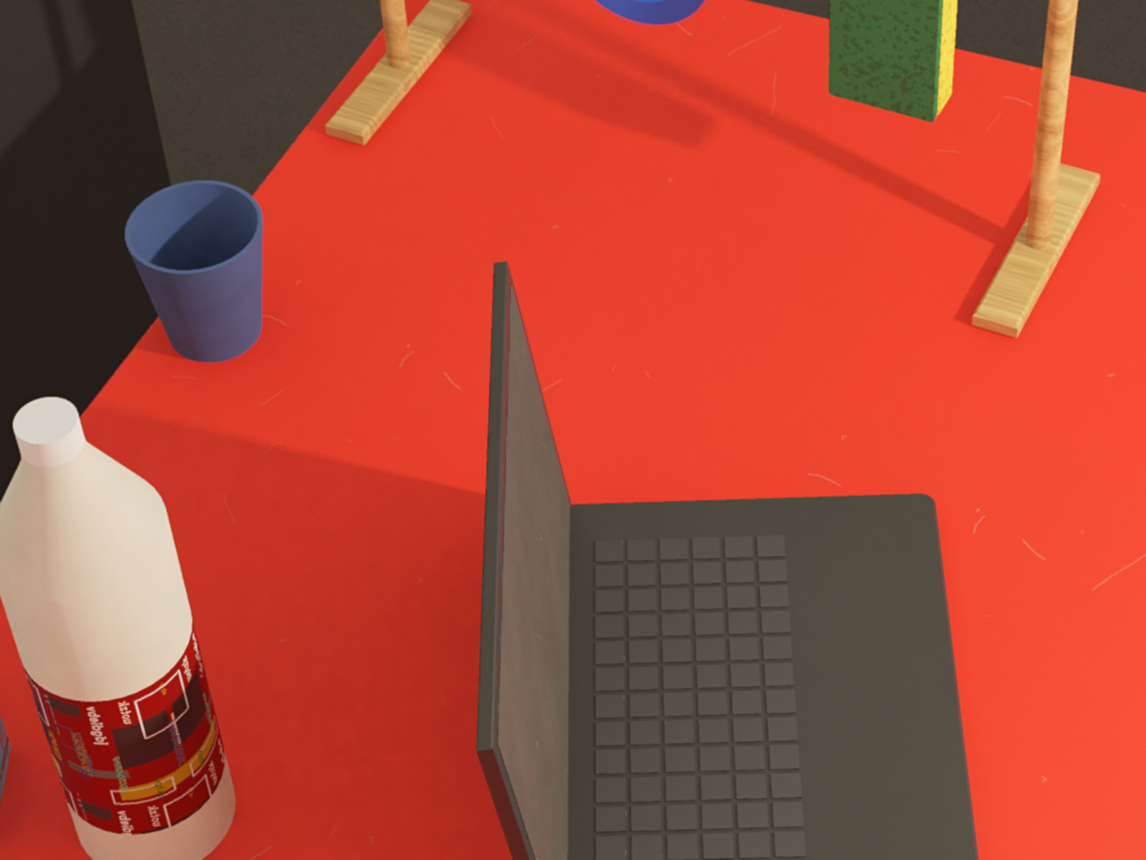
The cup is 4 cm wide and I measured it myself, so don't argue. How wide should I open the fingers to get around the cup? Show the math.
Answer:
True span ≈ 4.0 cm (given)
There's nothing to calculate: the width is 4.0 cm.
